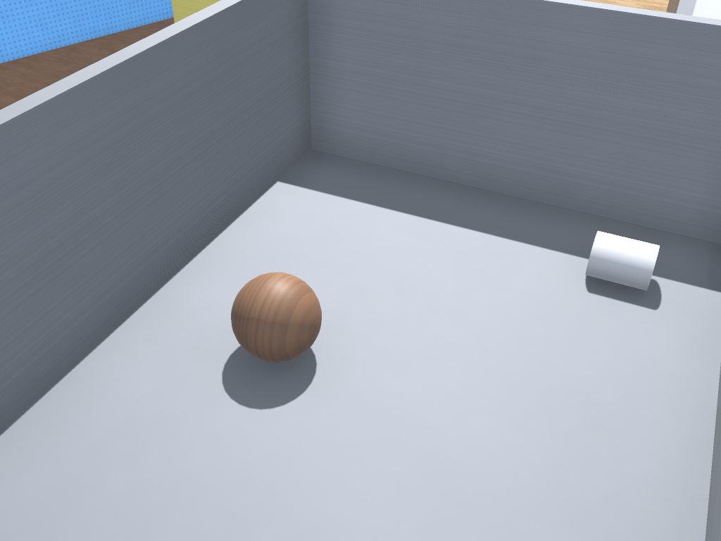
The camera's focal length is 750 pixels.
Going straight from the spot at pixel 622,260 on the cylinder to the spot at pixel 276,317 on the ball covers 25.4cm.
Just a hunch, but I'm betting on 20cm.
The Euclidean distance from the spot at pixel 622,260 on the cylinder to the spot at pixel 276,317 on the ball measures 25.4cm.
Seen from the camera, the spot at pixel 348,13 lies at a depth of 61.9cm.
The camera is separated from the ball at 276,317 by 44.1cm.
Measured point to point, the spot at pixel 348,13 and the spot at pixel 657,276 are 32.4cm apart.
